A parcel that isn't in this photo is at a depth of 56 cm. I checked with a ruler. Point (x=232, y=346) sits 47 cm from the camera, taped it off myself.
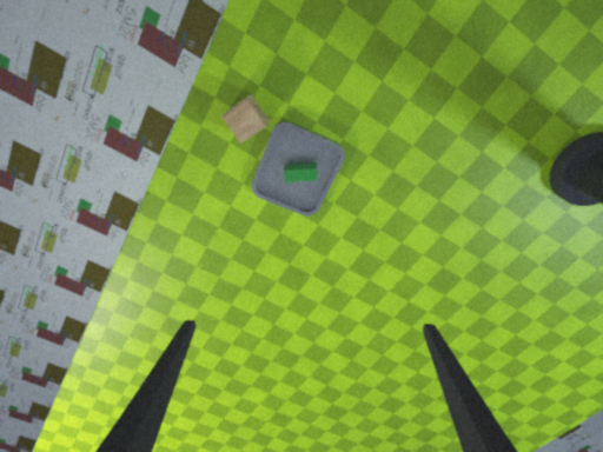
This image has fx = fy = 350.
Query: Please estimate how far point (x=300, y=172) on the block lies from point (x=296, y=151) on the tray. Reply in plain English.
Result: 2.3 cm
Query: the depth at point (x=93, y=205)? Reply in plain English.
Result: 111.5 cm from the camera.
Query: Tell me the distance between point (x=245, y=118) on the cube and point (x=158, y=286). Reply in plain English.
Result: Straight line: 24.1 cm.
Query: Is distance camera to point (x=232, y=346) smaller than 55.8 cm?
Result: Yes.
